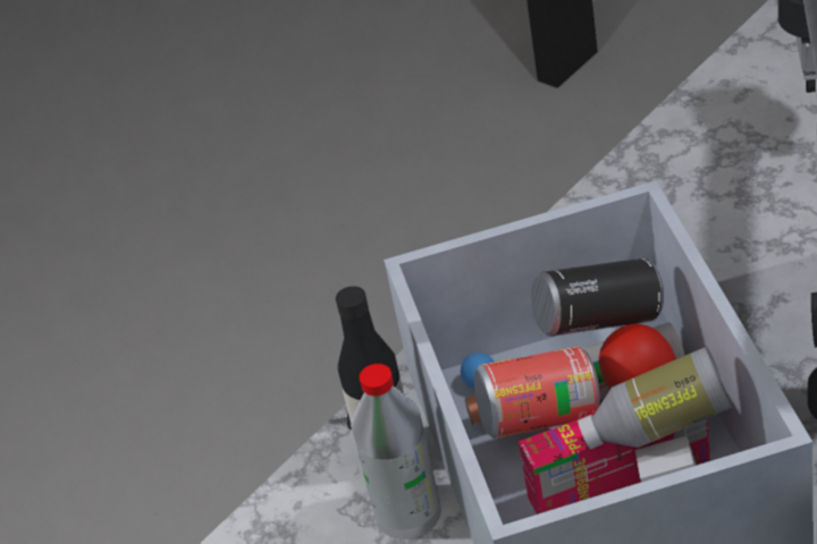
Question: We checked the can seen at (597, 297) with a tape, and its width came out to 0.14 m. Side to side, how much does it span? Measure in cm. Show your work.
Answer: Physical size ≈ 14.0 cm (as stated)
No estimate is needed, so the answer is 14.0 cm.
